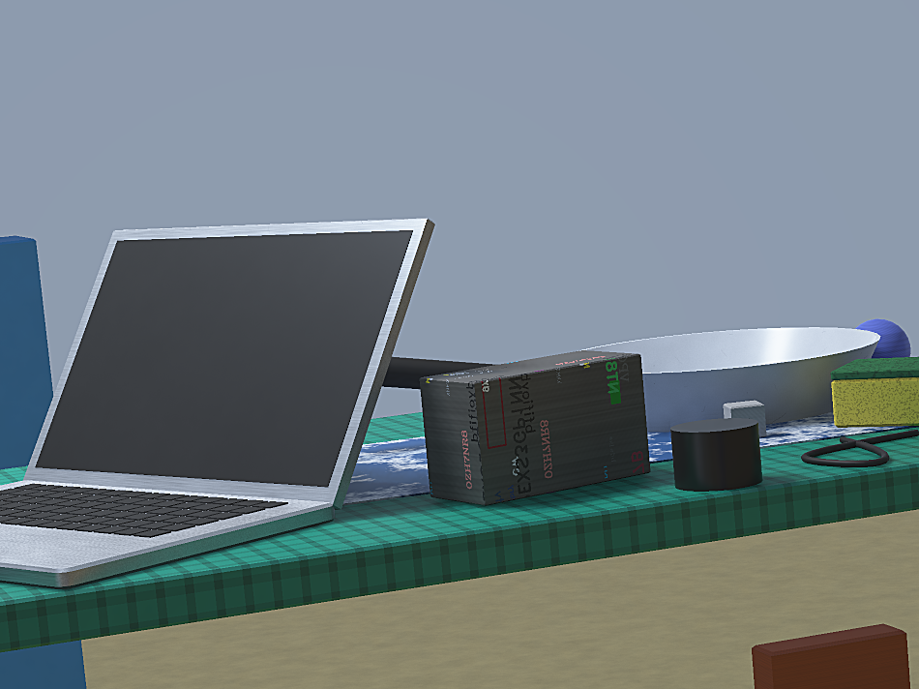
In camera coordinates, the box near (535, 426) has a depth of 1.6 meters.
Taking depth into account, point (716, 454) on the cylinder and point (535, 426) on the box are 0.1 meters apart.
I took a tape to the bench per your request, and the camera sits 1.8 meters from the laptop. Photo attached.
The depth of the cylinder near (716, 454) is 1.6 meters.
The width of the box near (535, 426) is 0.1 meters.
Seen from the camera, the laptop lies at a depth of 1.8 meters.
